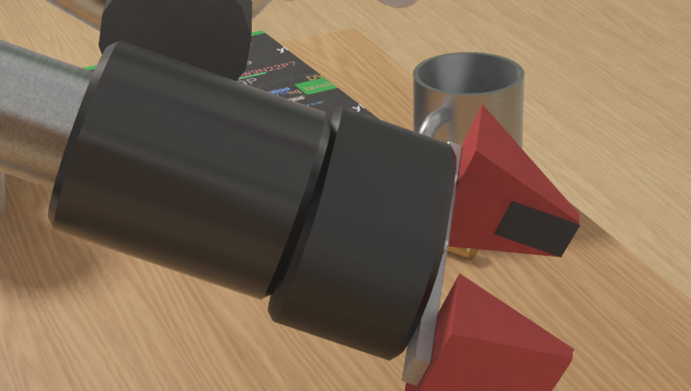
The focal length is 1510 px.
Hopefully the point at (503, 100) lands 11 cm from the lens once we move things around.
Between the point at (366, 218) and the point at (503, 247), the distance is 8.9 cm.
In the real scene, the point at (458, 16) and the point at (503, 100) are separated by 246.2 cm, point to point.
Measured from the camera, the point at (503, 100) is 90.4 cm away.
